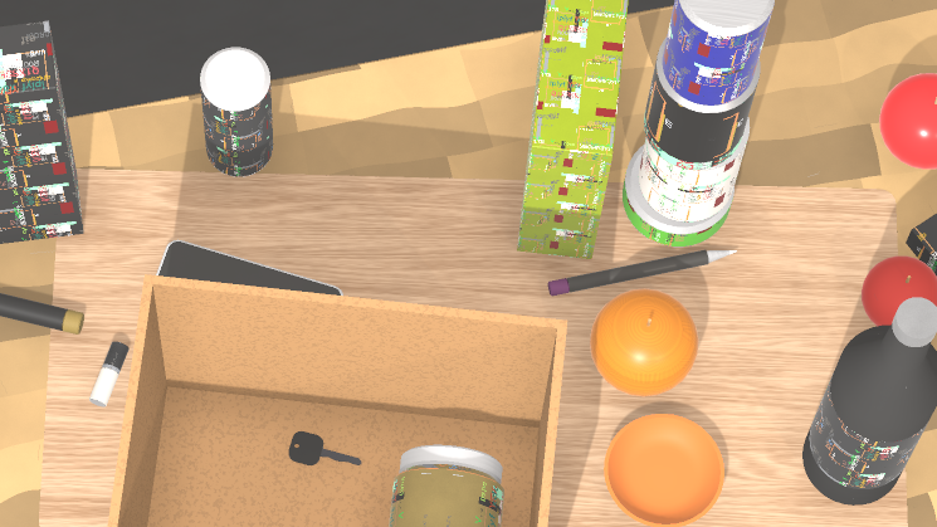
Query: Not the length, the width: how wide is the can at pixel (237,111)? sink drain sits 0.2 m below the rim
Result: 0.05 m, roughly.
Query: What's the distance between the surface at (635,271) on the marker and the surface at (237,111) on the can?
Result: Just about 0.34 m.
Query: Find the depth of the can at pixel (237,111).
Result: The depth is 2.46 m.
